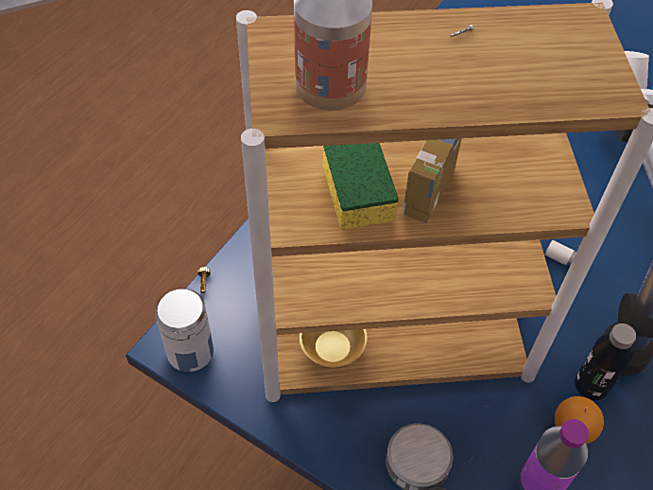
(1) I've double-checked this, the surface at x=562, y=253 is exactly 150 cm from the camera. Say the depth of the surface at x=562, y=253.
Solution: Using the given value, 150 cm.
